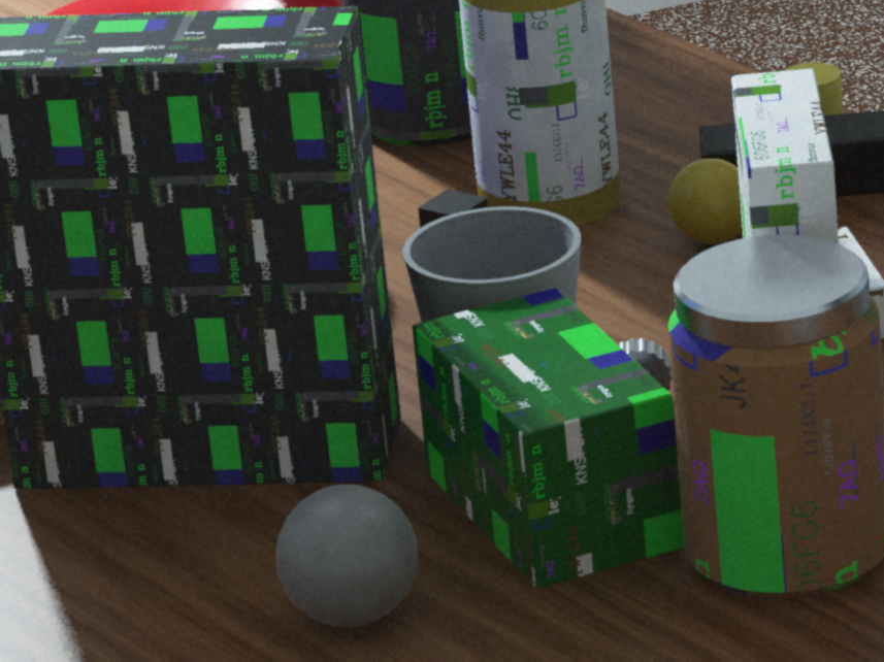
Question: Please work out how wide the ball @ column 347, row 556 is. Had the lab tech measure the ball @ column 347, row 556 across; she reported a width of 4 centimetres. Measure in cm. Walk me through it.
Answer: Actual span = 4.0 cm (as stated)
Answer: 4.0 cm
